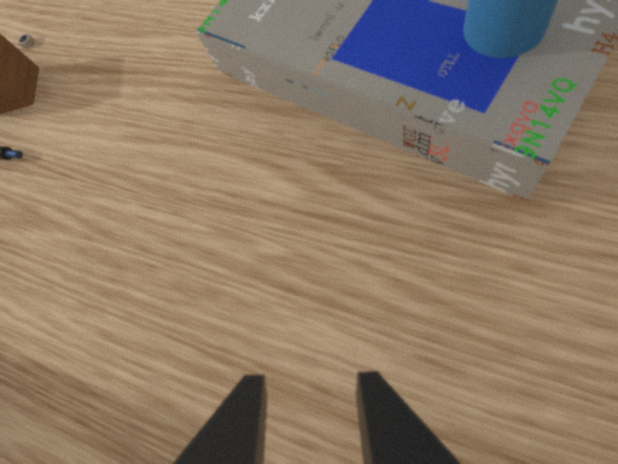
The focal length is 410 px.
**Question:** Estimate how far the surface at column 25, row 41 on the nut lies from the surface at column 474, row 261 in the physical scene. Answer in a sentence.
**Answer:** Taking depth into account, the surface at column 25, row 41 on the nut and the surface at column 474, row 261 are 0.351 metres apart.

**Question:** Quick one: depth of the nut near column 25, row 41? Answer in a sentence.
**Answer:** The camera sees the nut near column 25, row 41 at a depth of 0.306 metres.

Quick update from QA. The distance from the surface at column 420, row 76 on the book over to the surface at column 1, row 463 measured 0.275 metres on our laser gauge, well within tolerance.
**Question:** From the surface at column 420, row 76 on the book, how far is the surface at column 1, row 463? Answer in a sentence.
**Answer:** The direct distance between the surface at column 420, row 76 on the book and the surface at column 1, row 463 works out to 0.275 metres.

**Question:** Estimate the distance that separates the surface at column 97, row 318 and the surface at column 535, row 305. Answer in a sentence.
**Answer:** The 3D distance between the surface at column 97, row 318 and the surface at column 535, row 305 comes to 0.214 metres.

